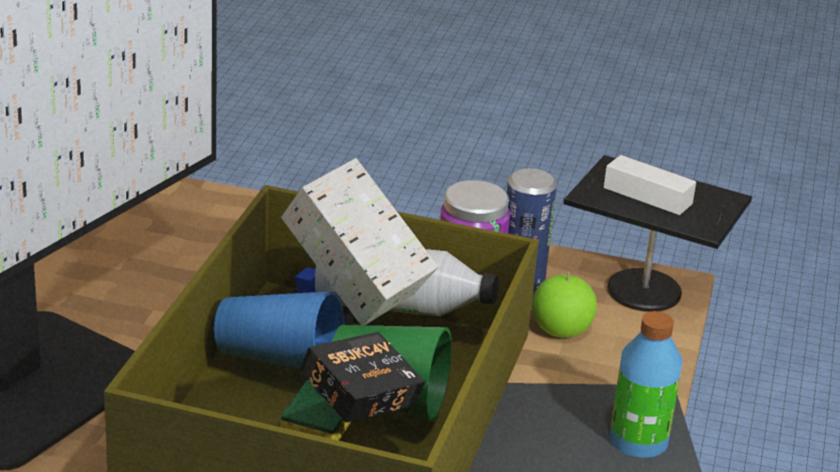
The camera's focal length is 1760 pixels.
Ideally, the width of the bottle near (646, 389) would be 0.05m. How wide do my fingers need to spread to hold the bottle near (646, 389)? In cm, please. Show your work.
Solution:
Distance: about 167.2 cm
Edge pixels: (618, 379), (677, 389)
Span in pixels = sqrt((677 - 618)^2 + (389 - 379)^2) = 60 px
Real span = distance * span in pixels / focal length = 167.2 * 60 / 1760 = 5.7 cm
